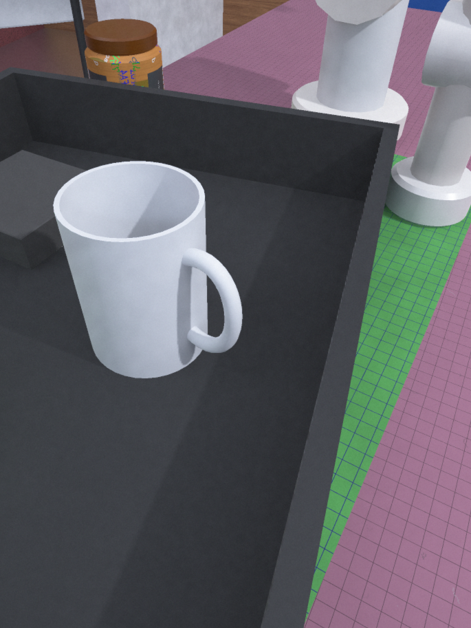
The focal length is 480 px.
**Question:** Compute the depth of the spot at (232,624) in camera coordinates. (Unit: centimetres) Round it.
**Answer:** 21 centimetres

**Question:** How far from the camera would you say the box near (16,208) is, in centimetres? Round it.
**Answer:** 39 centimetres

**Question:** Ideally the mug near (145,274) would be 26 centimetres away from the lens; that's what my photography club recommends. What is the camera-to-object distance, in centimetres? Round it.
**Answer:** 25 centimetres

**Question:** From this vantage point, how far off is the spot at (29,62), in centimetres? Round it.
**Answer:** 319 centimetres

